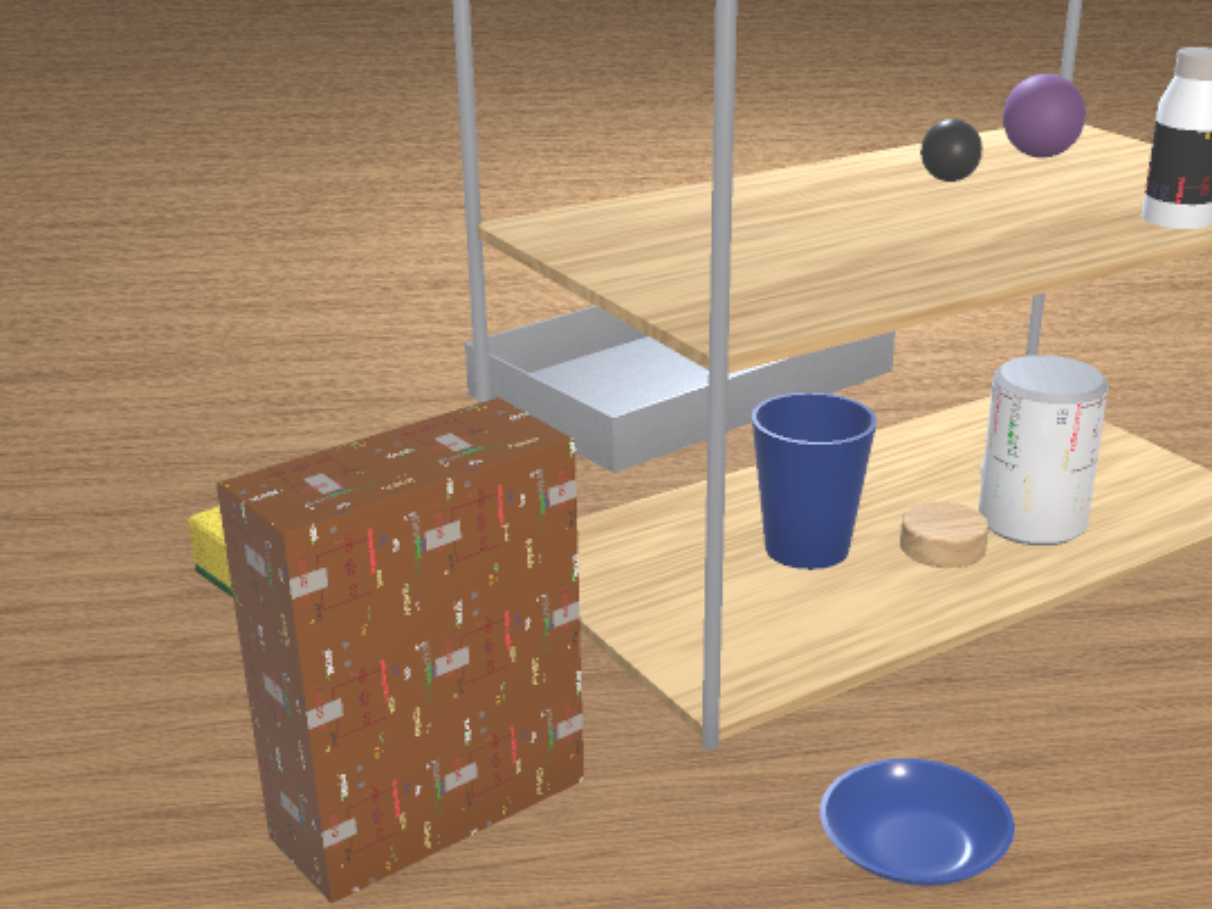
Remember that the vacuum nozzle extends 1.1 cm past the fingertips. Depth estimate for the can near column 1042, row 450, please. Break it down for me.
Physical size: about 12.5 cm
Endpoints: (1032, 545), (1053, 357)
Size in the image = sqrt((1053 - 1032)^2 + (545 - 357)^2) = 189 px
Focal length: about 1560 px
Depth = focal length * physical size / size in the image = 1560 * 12.5 / 189 = 103.2 cm
